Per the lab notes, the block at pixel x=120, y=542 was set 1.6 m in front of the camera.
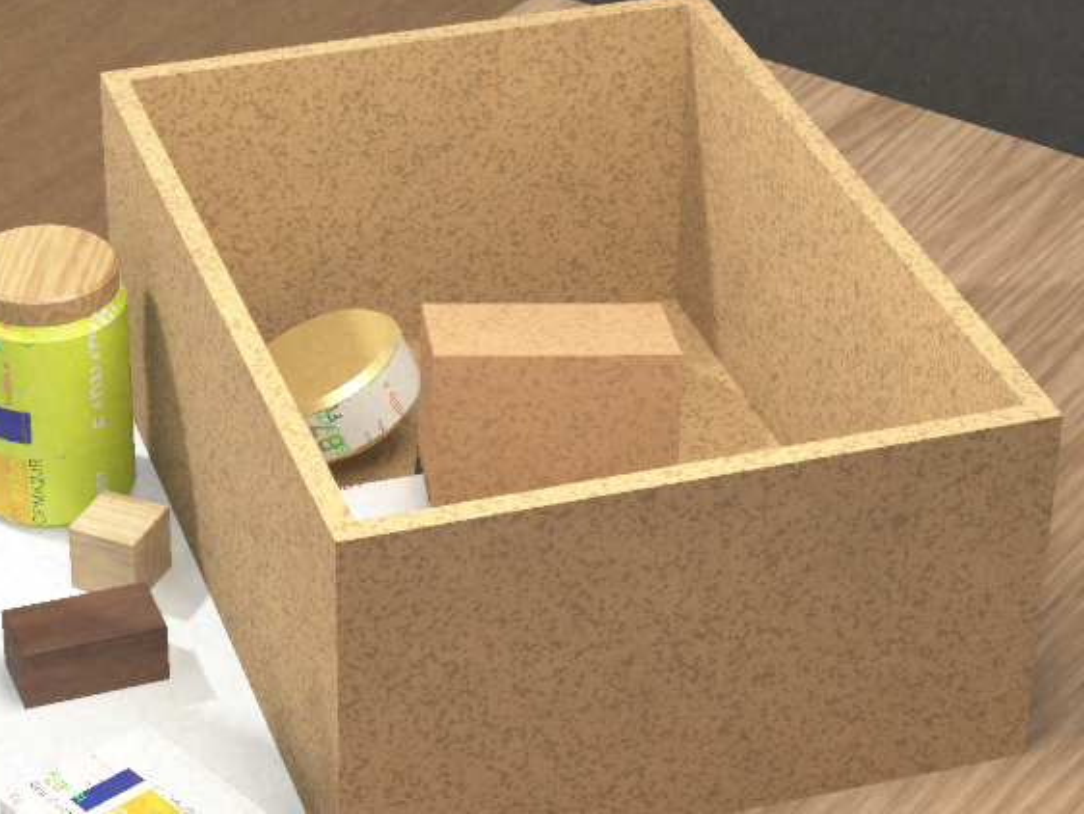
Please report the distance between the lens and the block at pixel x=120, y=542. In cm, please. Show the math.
Distance from the camera = 160.0 cm, as given
So the depth is 160.0 cm.
